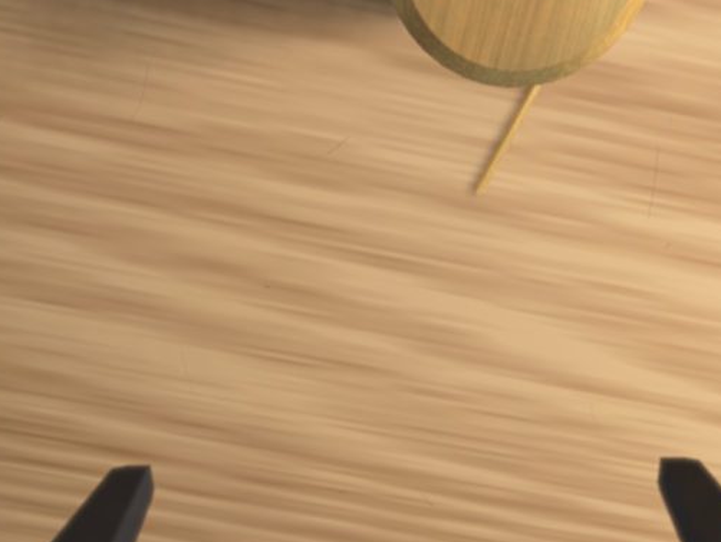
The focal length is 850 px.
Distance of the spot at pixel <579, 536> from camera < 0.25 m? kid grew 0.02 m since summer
No
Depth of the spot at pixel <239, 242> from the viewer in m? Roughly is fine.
0.33 m
